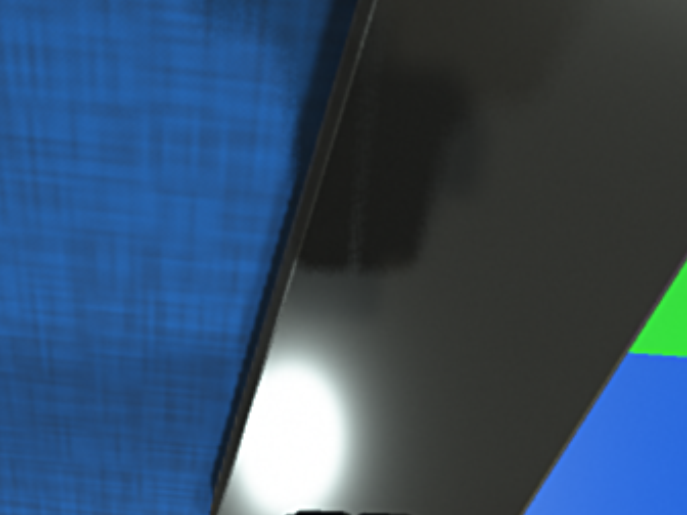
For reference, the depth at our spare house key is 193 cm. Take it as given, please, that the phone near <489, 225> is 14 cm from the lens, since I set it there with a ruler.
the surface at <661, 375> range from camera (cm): 17
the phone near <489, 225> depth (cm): 14
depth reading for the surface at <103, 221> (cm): 15
